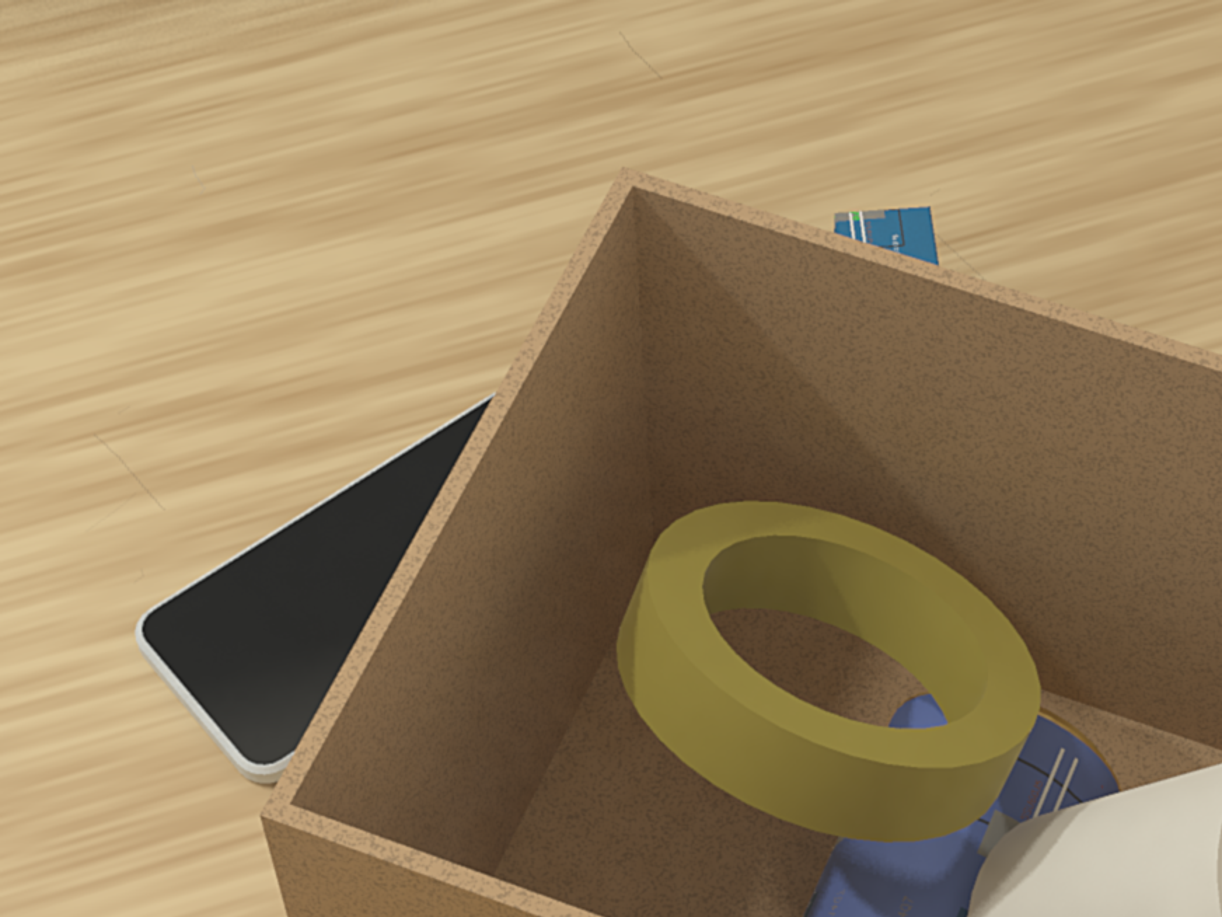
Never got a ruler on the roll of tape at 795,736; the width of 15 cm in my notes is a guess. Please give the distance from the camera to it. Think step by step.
True span ~ 10.2 cm
Endpoints: (640, 579), (1012, 765)
Span in pixels = sqrt((1012 - 640)**2 + (765 - 579)**2) = 416 px
Focal length ~ 3300 px
Distance from the camera = focal length * true span / span in pixels = 3300 * 10.2 / 416 = 80.9 cm
